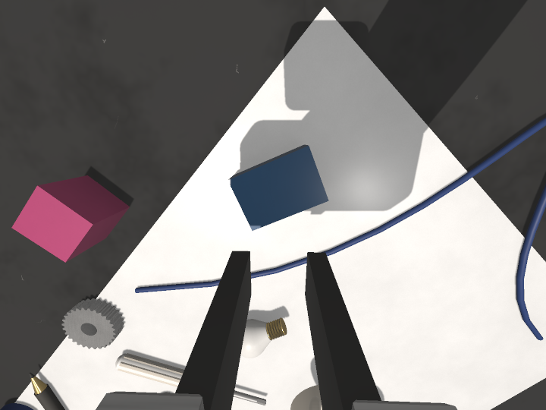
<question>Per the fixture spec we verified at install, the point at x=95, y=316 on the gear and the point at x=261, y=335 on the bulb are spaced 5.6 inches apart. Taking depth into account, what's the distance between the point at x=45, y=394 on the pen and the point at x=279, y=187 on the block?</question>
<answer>approximately 12.5 inches</answer>
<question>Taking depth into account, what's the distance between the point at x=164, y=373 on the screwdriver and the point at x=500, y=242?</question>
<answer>approximately 12.5 inches</answer>
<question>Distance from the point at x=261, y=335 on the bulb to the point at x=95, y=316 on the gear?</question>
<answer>5.6 inches</answer>
